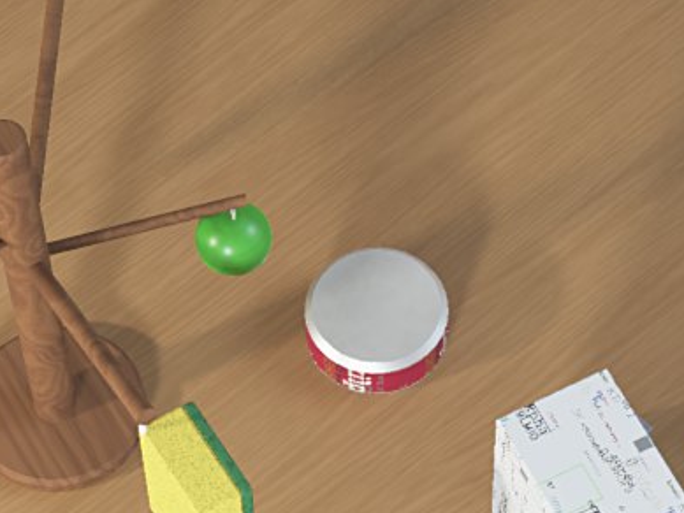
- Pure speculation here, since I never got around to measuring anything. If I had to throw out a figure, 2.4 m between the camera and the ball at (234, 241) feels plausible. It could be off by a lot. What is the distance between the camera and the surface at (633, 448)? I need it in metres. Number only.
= 1.74
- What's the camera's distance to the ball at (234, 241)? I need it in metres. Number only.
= 1.84
